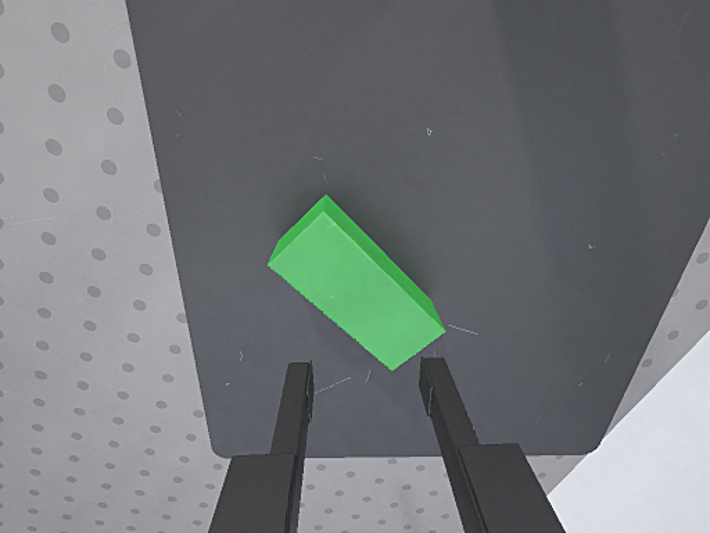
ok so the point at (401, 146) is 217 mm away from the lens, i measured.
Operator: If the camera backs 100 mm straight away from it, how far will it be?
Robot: 317 mm
